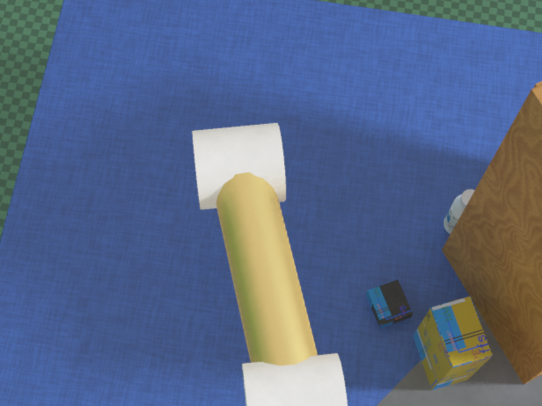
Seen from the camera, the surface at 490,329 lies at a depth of 1.58 meters.
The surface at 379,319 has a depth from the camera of 1.56 meters.
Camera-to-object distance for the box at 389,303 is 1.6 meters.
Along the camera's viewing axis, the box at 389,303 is 1.6 meters out.
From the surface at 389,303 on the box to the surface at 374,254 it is 0.1 meters.
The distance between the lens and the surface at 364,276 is 1.64 meters.
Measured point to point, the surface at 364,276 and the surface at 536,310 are 0.33 meters apart.
